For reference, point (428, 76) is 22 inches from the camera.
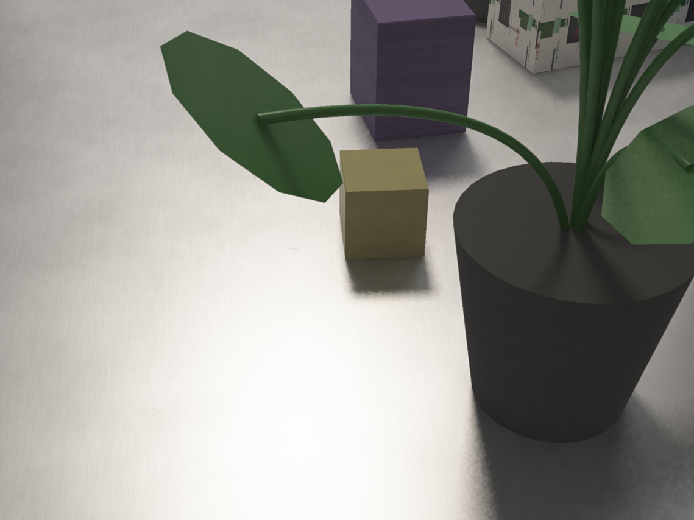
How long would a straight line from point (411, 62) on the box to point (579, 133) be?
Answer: around 9 inches
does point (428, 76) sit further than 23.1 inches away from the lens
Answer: no
